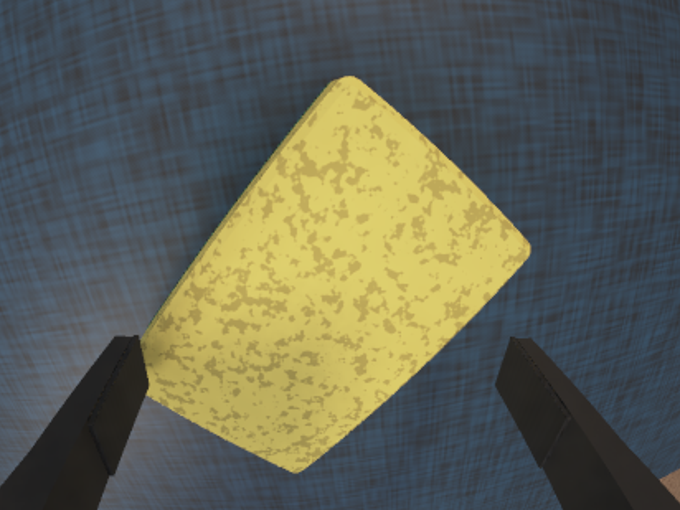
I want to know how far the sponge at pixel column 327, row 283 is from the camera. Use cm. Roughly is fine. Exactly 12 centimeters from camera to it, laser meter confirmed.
12 centimeters
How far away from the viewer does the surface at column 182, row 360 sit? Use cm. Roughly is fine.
Around 12 centimeters
